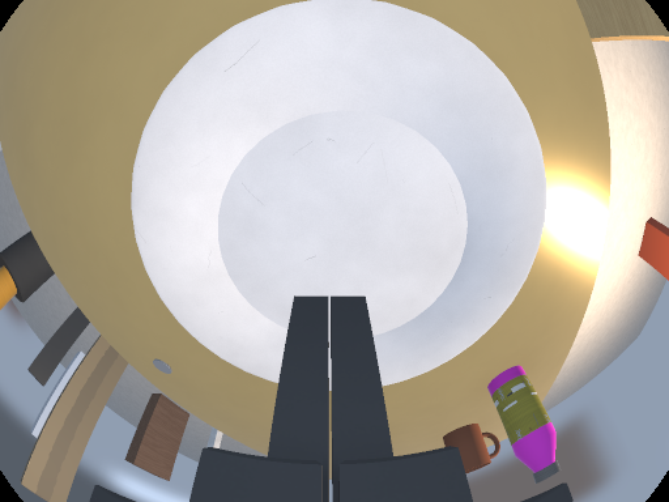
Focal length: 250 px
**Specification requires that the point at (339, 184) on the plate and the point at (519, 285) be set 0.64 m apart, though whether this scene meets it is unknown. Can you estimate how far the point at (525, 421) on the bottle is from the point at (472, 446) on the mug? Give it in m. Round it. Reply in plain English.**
Going straight from the point at (472, 446) on the mug to the point at (525, 421) on the bottle covers 0.17 m.

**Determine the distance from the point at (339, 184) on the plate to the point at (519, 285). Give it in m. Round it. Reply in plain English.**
The point at (339, 184) on the plate and the point at (519, 285) are 0.14 m apart.

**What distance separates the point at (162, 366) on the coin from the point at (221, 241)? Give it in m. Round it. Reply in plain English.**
As the crow flies, the point at (162, 366) on the coin to the point at (221, 241) is 0.19 m.

